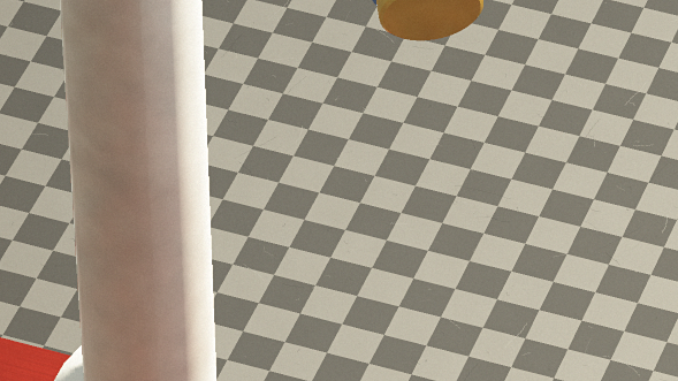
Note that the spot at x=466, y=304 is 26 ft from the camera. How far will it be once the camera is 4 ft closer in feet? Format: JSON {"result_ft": 22}
